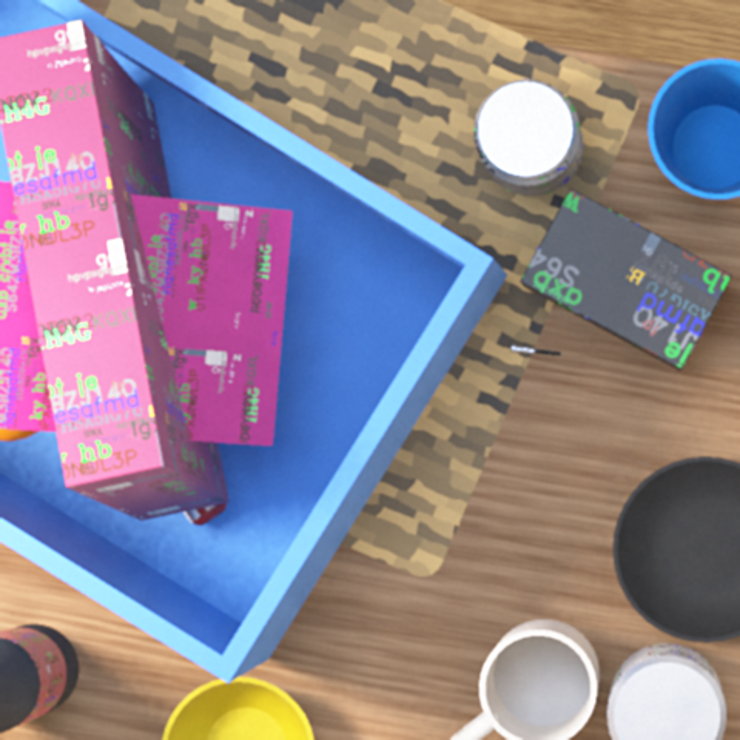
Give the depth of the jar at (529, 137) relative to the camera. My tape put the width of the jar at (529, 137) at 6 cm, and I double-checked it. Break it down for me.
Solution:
True span = 6.0 cm (given)
Edges: (482, 161), (576, 114)
Apparent span = √((576 - 482)² + (161 - 114)²) = 105 px
Focal length ≈ 2750 px
Depth = focal length · true span / apparent span = 2750 · 6.0 / 105 = 157.1 cm
